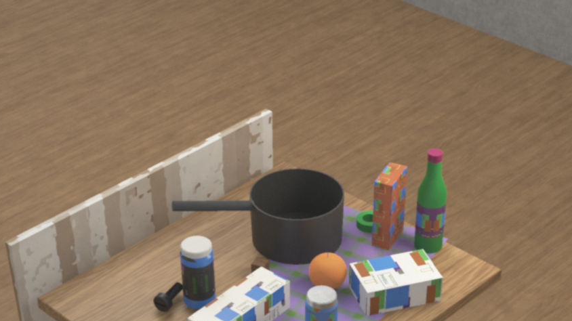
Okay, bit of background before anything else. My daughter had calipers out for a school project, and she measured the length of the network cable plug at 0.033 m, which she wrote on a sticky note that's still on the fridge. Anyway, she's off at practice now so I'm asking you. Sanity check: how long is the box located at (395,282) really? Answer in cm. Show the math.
Depth ≈ 235.1 cm
Endpoints: (352, 291), (439, 273)
Apparent size = √((439 - 352)² + (291 - 273)²) = 89 px
Focal length ≈ 1180 px
Actual size = depth × apparent size / focal length = 235.1 × 89 / 1180 = 17.7 cm
